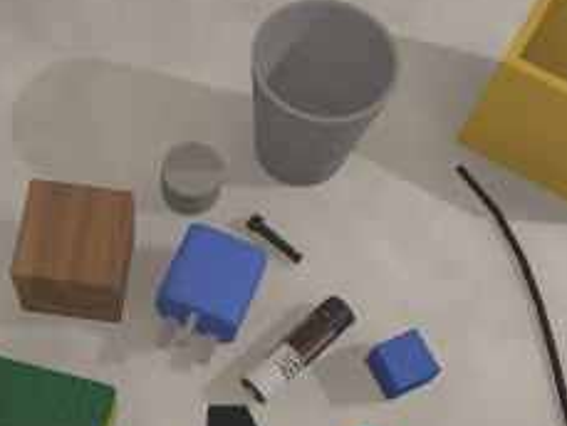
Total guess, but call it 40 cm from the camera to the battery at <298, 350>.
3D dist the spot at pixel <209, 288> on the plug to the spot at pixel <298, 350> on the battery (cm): 5
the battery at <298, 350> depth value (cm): 46
